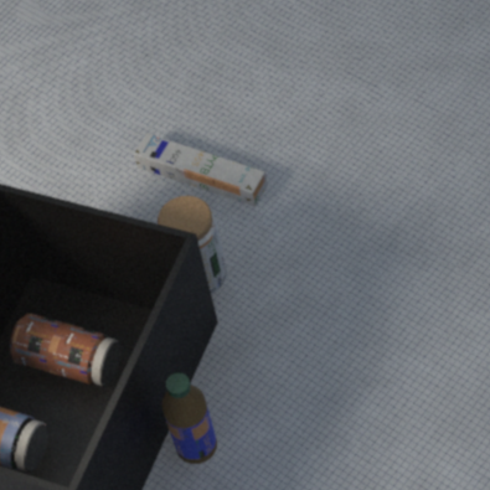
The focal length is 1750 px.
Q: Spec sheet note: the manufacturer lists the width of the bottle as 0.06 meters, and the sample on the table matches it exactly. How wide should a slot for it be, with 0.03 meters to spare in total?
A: 0.09 meters.
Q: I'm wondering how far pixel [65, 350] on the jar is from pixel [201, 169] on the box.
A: 0.39 meters.
